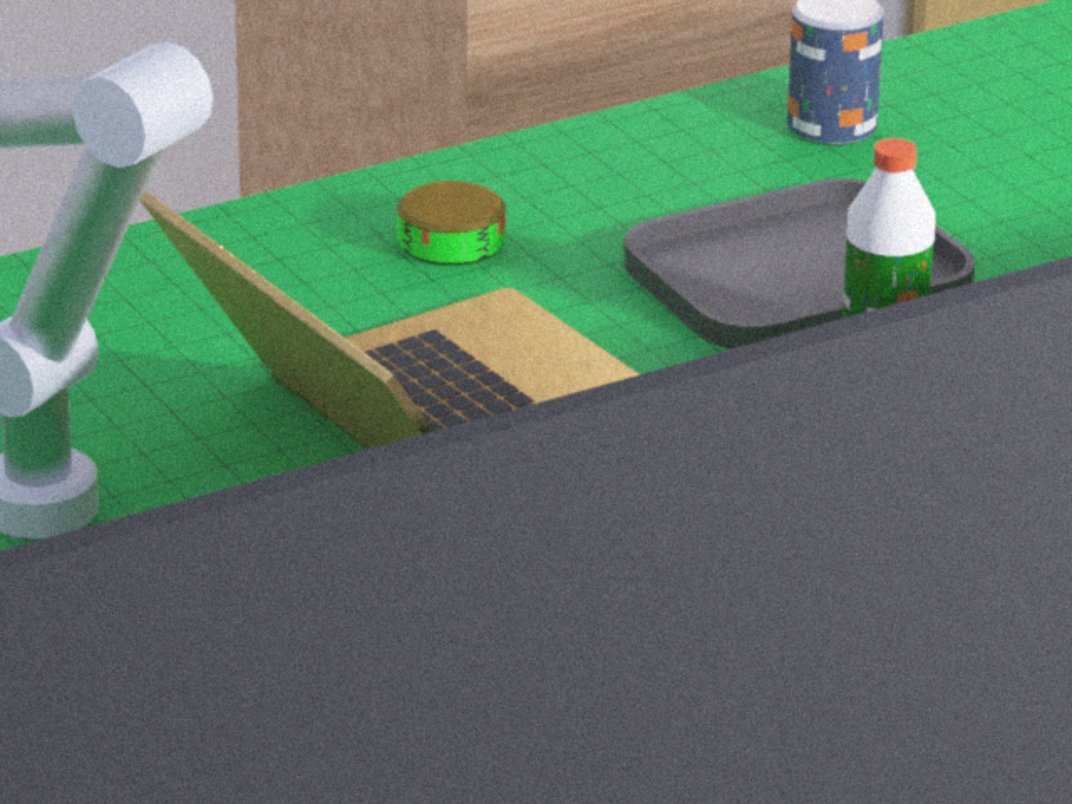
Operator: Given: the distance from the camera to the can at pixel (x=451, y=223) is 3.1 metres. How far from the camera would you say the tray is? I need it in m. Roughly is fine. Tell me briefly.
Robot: That's 3.1 metres.
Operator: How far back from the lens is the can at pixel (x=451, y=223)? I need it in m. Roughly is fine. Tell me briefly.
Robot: Using the given value, 3.1 metres.
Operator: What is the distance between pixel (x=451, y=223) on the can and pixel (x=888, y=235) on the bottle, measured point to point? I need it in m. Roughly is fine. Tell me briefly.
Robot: Straight line: 0.4 metres.
